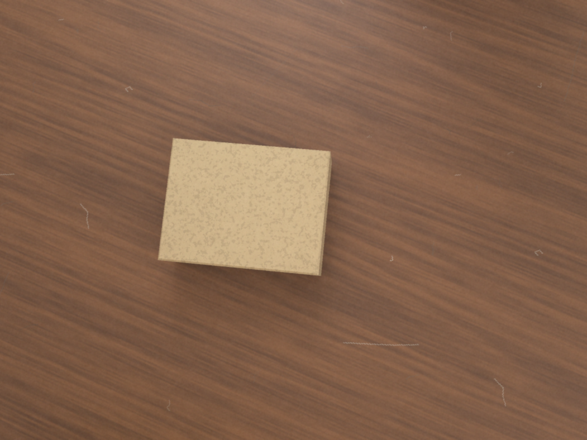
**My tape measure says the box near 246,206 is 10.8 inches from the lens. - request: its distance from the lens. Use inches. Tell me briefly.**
Using the given value, 10.8 inches.

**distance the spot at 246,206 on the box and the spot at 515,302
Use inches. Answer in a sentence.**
I get 5.6 inches.

